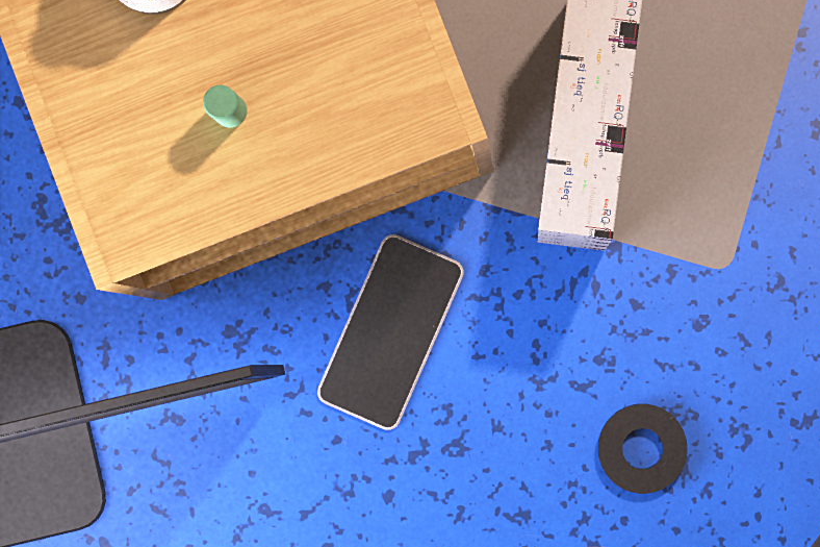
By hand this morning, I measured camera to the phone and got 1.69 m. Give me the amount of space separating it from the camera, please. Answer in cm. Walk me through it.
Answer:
Distance from the camera = 169.0 cm (as stated)
So the depth is 169.0 cm.
